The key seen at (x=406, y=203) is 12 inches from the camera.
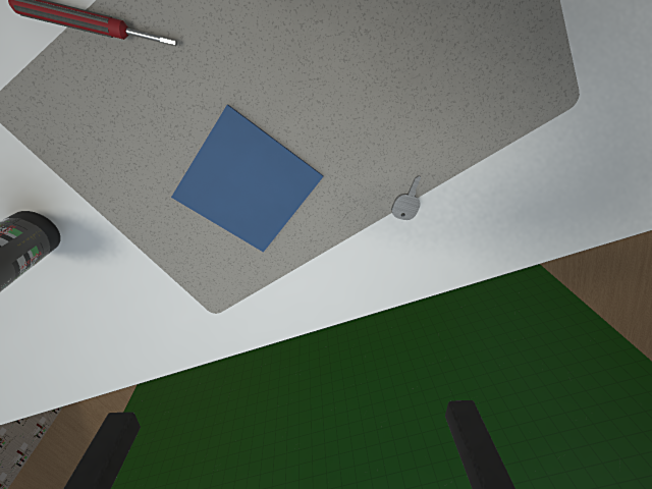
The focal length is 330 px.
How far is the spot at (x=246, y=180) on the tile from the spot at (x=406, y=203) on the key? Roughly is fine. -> 6 inches
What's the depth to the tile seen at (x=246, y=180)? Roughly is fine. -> 11 inches
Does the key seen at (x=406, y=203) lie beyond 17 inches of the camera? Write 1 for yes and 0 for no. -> 0
